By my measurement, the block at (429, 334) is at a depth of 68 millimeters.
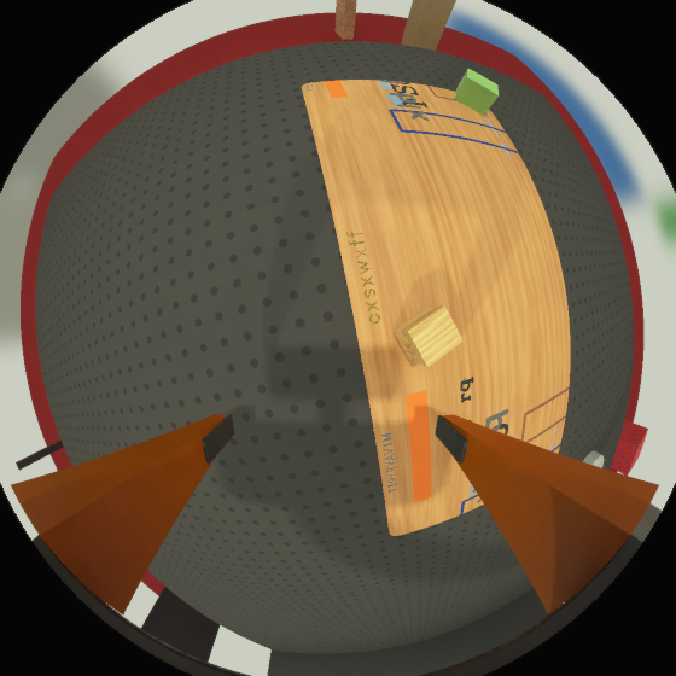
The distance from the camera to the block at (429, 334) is 68 millimeters.
